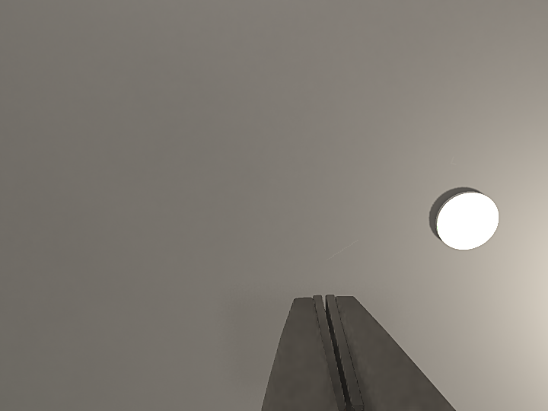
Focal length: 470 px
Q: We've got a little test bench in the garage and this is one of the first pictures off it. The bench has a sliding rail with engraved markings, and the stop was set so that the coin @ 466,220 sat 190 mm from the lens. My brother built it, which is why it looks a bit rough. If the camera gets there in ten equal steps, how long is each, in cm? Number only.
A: 1.9
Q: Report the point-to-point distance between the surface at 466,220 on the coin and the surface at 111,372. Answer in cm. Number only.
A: 16.9
